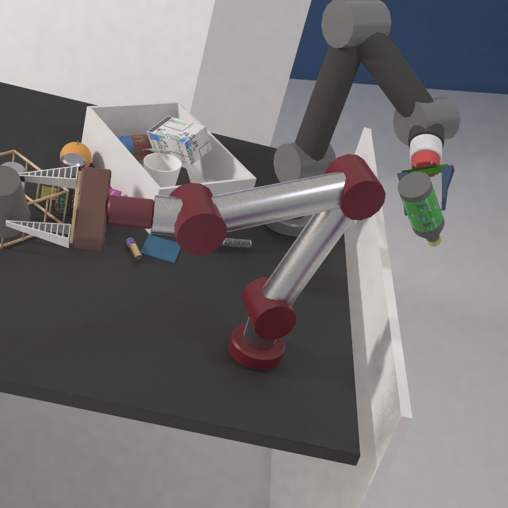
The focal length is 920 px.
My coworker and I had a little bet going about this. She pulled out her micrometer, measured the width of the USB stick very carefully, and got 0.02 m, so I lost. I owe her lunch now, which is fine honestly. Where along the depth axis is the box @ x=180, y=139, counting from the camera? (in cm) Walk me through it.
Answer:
Real size ~ 8.9 cm
Opposite edges: (174, 155), (185, 121)
Size in pixels = sqrt((185 - 174)**2 + (155 - 121)**2) = 36 px
Distance = focal length * real size / size in pixels = 920 * 8.9 / 36 = 227.4 cm
